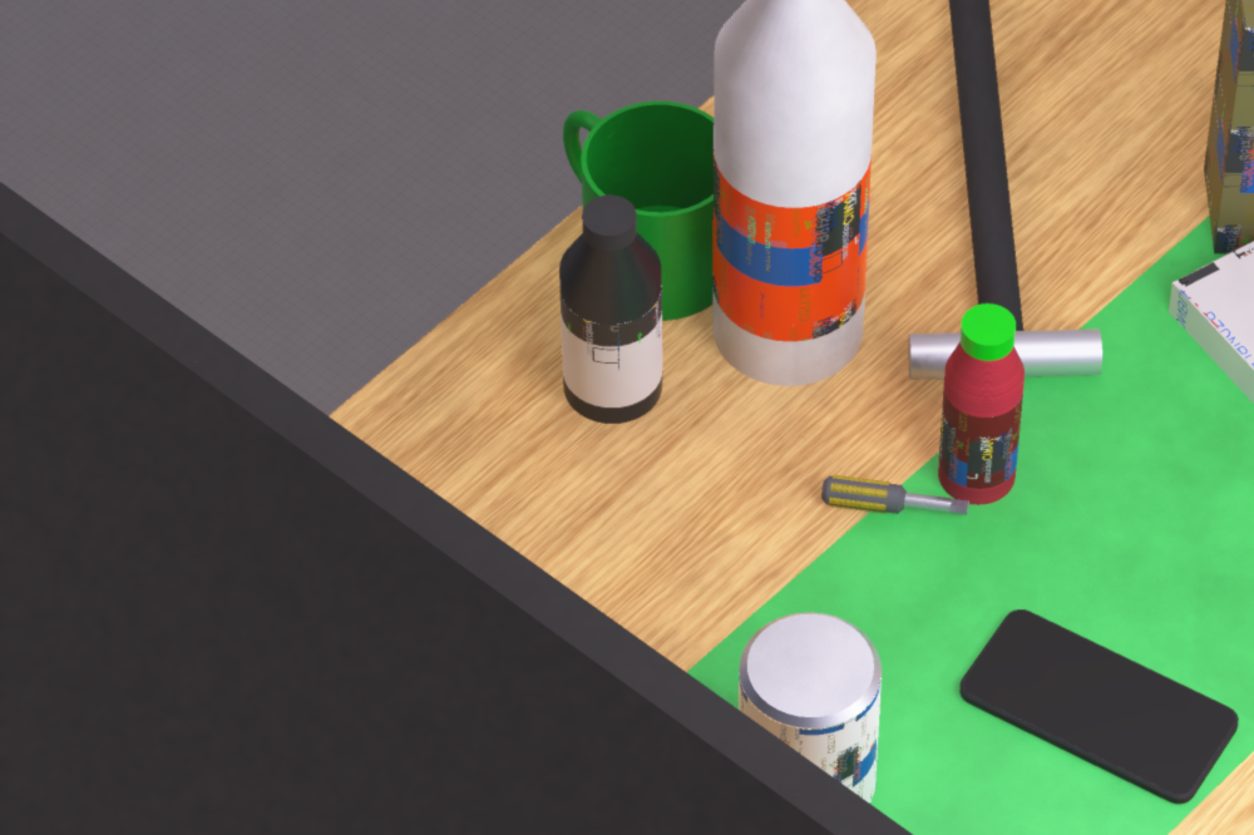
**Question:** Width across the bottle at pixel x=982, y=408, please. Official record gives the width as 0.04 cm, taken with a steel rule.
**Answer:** I think there's been a mix-up: it looks like 0.04m, not 0.04 cm.

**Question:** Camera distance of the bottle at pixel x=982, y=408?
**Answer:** 2.46m.

